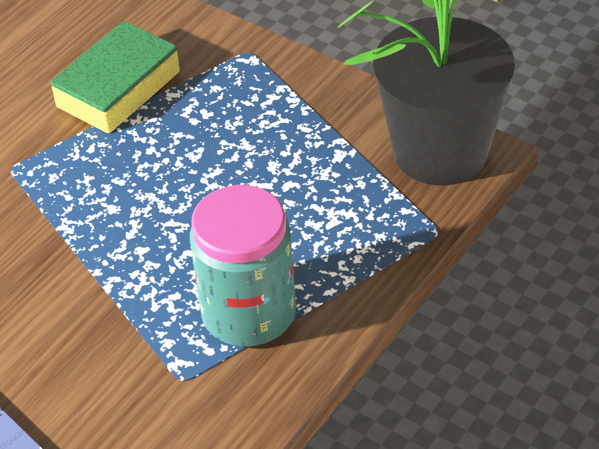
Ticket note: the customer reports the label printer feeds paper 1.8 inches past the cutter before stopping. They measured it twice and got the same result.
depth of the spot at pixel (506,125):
106.7 inches.
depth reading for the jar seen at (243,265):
46.1 inches.
